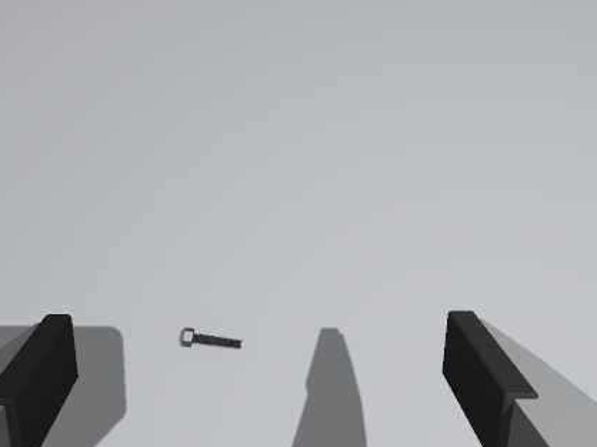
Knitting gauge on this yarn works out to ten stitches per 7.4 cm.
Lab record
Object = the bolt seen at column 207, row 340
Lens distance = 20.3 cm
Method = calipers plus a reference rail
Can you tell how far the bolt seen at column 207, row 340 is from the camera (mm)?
203 mm, going by the figure you gave.

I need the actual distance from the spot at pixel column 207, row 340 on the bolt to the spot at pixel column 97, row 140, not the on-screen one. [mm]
I get 104 mm.

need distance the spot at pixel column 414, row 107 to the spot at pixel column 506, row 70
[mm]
56 mm

